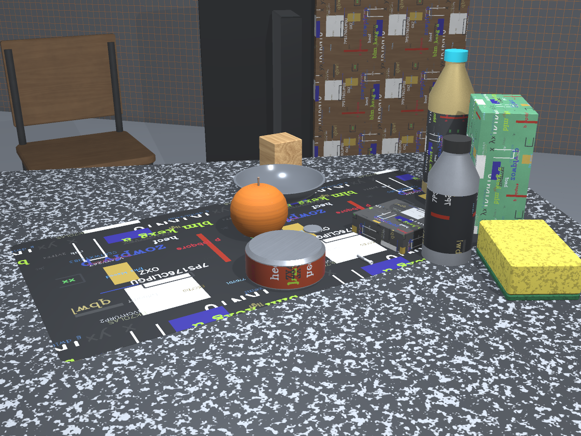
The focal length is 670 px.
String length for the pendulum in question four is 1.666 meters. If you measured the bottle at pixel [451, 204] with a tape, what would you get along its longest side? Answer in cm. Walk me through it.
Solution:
Depth ≈ 72.3 cm
Edges: (444, 265), (458, 134)
Size in pixels = √((458 − 444)² + (265 − 134)²) = 132 px
Actual size = depth × size in pixels ÷ focal length = 72.3 × 132 ÷ 670 = 14.2 cm
